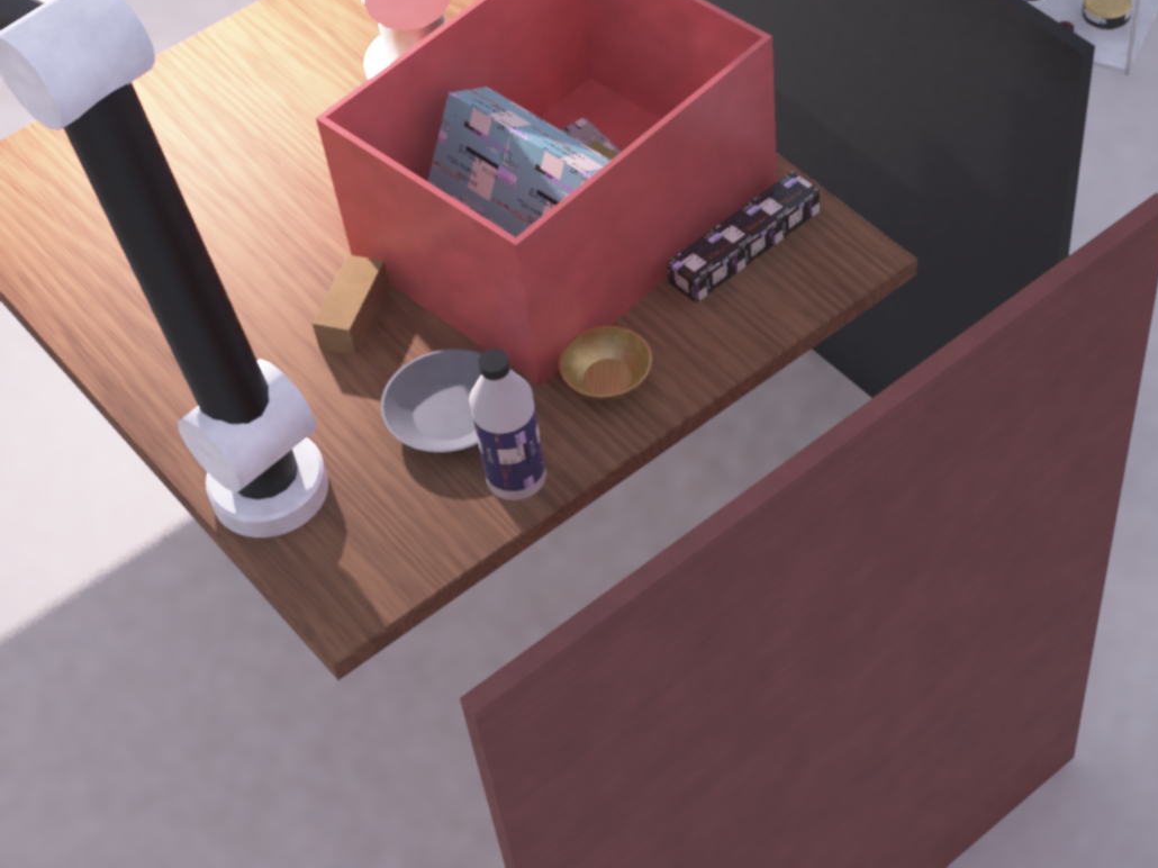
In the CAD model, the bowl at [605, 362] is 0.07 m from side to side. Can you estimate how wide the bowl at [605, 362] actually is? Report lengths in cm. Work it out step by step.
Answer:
True span ≈ 7.0 cm (from the question)
Answer: 7.0 cm
